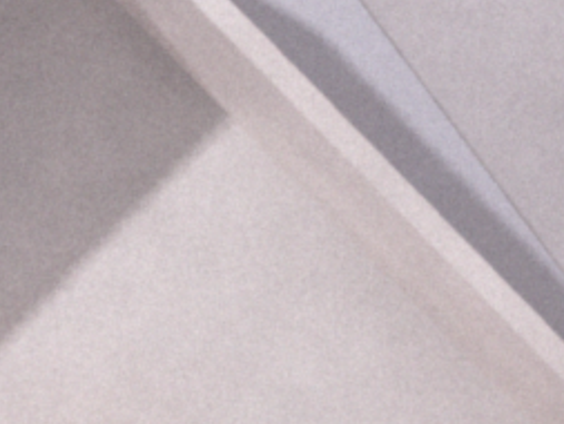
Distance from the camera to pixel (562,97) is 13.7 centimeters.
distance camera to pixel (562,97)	13.7 centimeters
